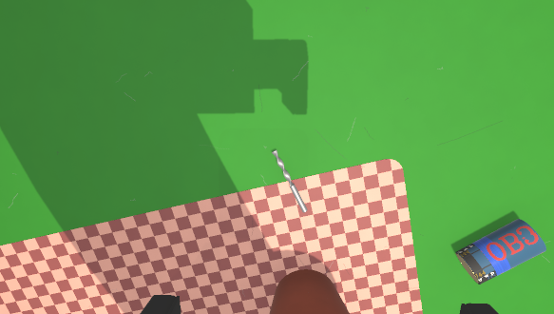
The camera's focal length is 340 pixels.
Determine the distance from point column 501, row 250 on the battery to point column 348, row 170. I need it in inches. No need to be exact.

6 in

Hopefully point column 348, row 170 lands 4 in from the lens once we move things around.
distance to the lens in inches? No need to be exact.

12 in

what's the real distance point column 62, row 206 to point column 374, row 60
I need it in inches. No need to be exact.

12 in

